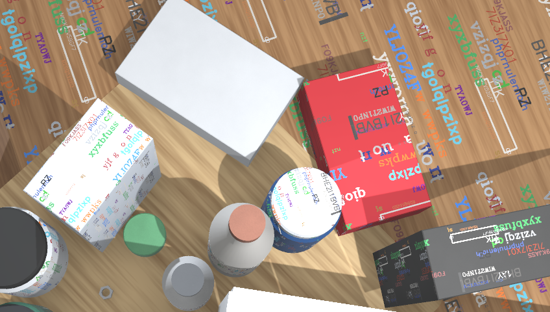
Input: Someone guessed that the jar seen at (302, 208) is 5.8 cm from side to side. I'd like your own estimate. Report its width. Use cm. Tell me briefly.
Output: The jar seen at (302, 208): about 7 centimetres.
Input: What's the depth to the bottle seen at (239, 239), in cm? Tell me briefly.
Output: About 72.5 centimetres.
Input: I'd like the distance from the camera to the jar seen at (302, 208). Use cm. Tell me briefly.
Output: Depth: 82.8 centimetres.
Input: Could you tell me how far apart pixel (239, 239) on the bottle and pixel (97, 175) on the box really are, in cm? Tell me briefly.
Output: Close to 14 centimetres.
